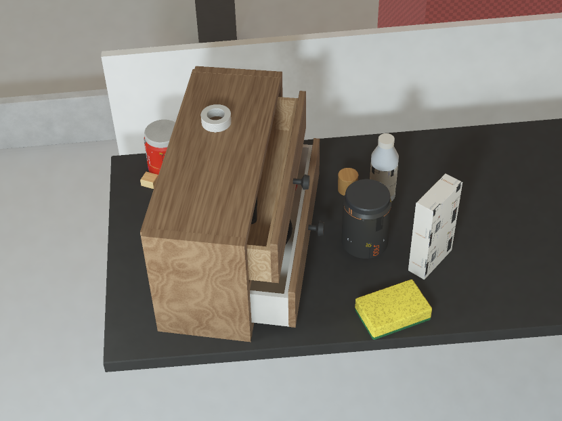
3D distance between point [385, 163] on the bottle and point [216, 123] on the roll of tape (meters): 0.35
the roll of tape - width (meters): 0.05
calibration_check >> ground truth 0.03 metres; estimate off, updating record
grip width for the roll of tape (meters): 0.03
